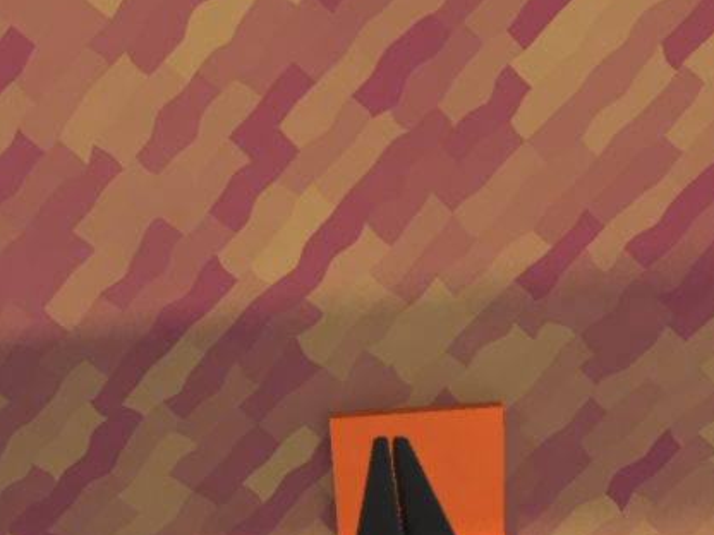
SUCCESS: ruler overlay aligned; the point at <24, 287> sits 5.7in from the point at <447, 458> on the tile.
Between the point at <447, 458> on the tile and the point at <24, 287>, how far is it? 5.7in
